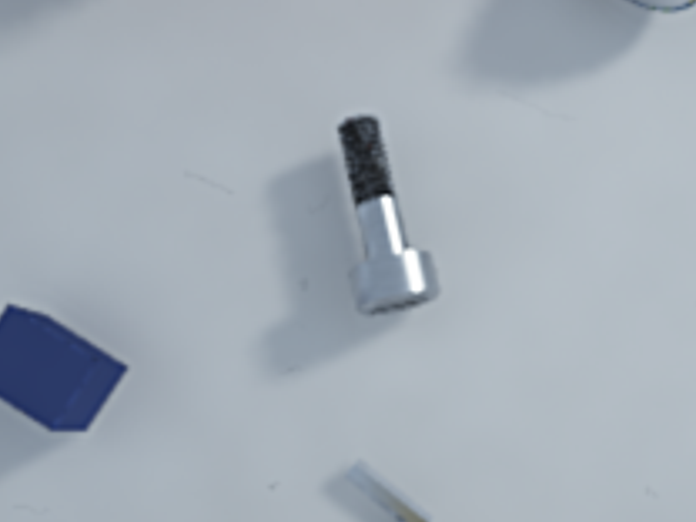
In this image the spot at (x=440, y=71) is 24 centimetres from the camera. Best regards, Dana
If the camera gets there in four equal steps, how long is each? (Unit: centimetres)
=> 6 centimetres
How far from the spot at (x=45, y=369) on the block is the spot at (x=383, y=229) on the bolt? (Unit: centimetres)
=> 9 centimetres
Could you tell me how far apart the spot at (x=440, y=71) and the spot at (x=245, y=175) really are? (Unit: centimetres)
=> 6 centimetres
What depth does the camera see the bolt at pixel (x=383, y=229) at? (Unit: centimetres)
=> 21 centimetres
